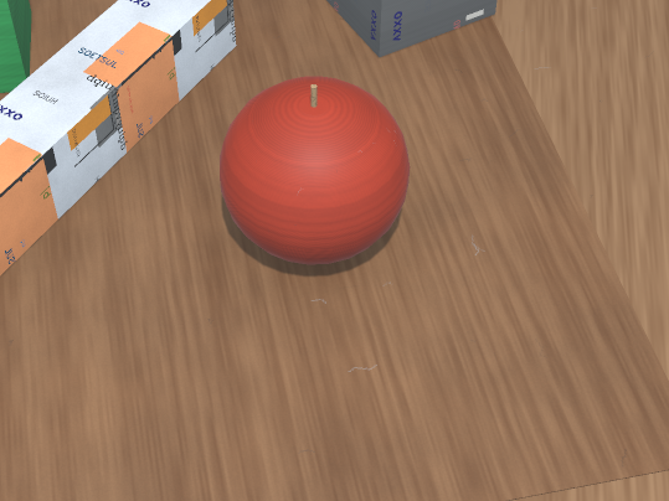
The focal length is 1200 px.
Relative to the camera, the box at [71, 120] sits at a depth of 20.4 inches.
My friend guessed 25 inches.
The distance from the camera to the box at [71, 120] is 20.4 inches.
